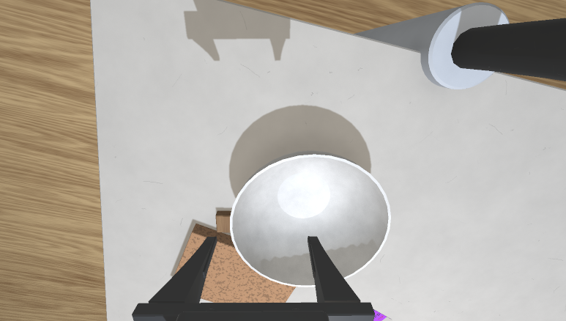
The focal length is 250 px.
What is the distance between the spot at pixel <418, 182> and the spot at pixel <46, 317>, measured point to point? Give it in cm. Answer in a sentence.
It's about 207.2 cm.
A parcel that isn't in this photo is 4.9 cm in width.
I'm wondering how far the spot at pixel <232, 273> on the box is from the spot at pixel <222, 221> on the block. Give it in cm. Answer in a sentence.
It comes to 9.6 cm.
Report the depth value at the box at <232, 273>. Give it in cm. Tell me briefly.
Maybe 40.8 cm.
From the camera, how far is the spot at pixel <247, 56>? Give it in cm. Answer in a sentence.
Its depth is about 30.5 cm.
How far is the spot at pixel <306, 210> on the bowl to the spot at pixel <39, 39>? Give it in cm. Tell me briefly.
~114.3 cm
